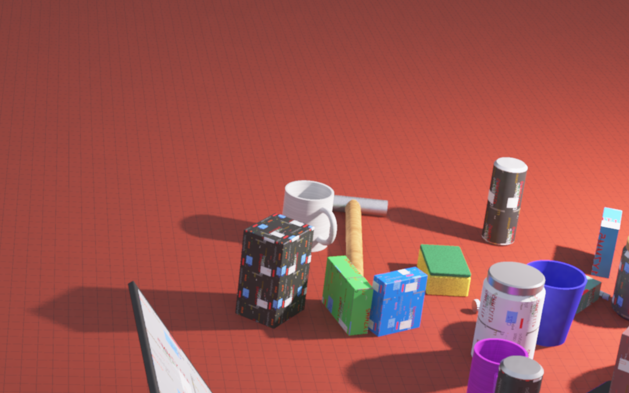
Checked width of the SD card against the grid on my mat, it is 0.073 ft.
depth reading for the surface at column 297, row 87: 10 ft.
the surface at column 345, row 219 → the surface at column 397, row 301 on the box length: 1 ft.
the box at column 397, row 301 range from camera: 7 ft.
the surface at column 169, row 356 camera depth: 6 ft.
